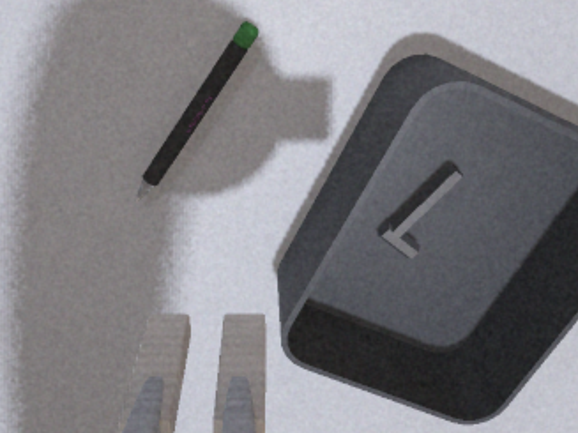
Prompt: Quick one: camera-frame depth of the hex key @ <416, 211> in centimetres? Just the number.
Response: 22.4

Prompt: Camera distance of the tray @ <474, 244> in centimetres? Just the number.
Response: 24.1

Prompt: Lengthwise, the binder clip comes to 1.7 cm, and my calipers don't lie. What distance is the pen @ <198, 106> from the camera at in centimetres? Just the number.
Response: 20

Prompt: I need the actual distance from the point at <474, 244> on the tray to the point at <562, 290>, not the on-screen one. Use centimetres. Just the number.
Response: 3.7

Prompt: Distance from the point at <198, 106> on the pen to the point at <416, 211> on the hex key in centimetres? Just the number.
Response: 9.6

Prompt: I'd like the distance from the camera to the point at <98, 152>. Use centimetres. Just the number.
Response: 21.5

